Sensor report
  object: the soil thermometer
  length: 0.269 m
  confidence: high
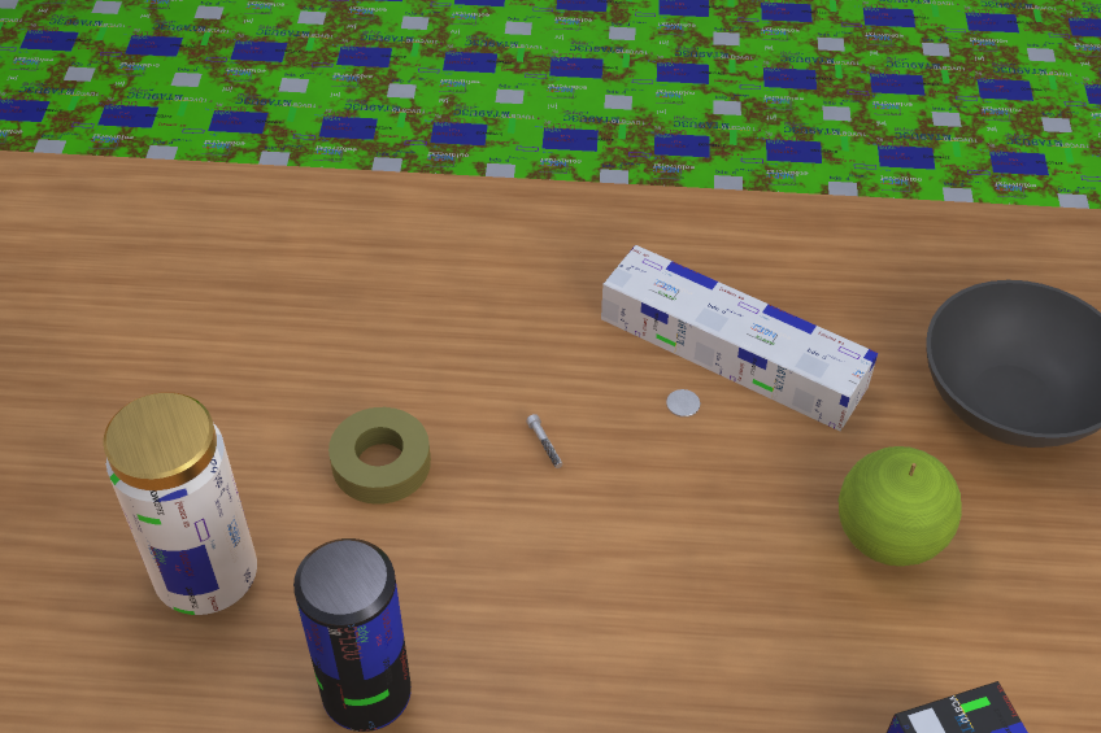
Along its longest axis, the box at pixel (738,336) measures 0.193 m.
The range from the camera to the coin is 1.002 m.
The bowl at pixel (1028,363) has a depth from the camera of 1.025 m.
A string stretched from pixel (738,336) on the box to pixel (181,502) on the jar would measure 0.395 m.
